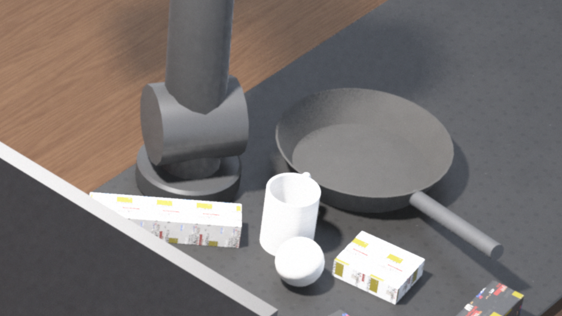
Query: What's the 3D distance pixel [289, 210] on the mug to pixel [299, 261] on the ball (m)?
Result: 0.07 metres
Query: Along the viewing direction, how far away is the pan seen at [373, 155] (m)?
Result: 3.41 metres
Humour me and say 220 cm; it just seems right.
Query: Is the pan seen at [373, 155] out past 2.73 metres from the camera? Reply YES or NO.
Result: YES
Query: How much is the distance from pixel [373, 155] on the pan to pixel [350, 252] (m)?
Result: 0.24 metres
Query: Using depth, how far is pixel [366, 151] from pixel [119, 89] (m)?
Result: 1.56 metres
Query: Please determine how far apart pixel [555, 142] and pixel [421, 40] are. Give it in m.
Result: 0.28 metres
